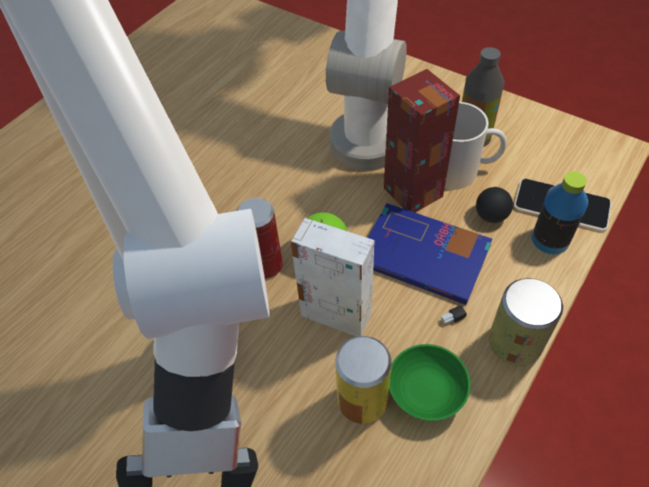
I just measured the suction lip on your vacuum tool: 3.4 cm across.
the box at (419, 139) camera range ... 86.9 cm
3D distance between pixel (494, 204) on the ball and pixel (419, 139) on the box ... 17.2 cm
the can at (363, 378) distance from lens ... 71 cm
